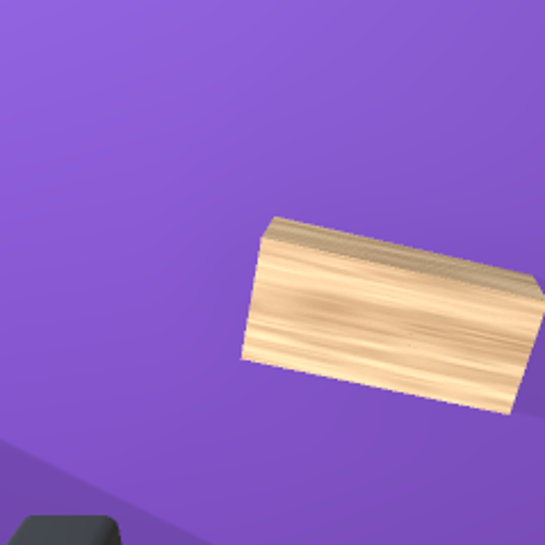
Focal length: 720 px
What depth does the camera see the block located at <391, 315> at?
20.2 cm

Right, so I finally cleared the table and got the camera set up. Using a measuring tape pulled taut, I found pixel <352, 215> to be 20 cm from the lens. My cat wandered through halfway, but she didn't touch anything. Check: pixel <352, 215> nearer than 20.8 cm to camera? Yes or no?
yes

